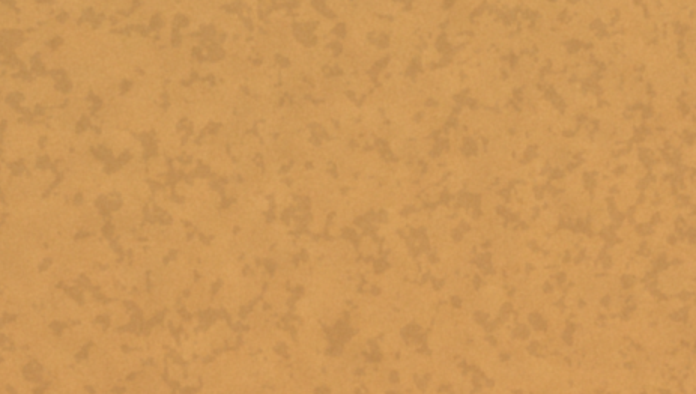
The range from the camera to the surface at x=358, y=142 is 11.5 in.
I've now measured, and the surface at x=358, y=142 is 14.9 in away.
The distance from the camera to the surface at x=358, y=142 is 14.9 in.
